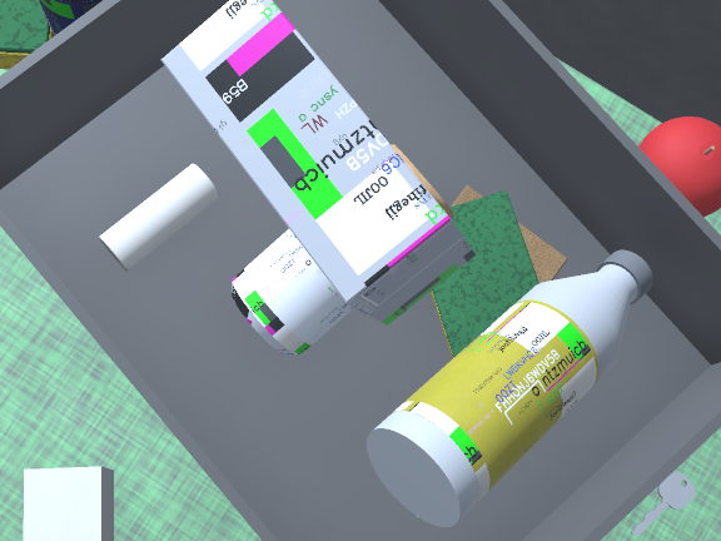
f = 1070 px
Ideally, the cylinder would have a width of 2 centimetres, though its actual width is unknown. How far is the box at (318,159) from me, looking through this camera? 51 centimetres
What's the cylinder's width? 3 centimetres
